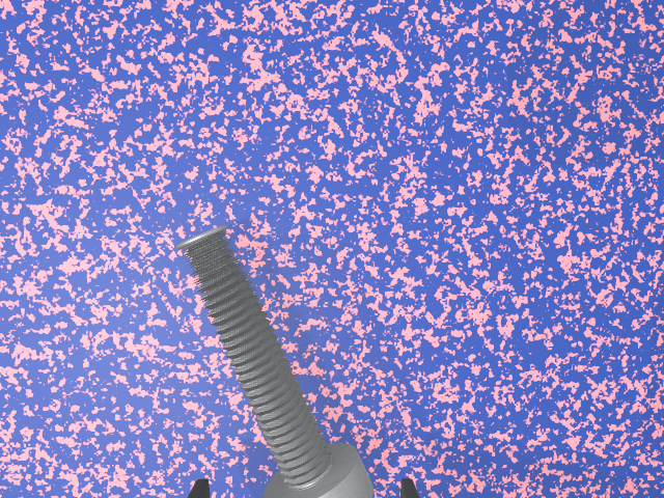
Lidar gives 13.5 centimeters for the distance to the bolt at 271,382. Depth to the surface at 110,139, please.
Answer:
14.7 centimeters
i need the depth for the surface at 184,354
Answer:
15.2 centimeters
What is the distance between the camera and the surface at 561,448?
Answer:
16.2 centimeters
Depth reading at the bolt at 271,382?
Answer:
13.5 centimeters
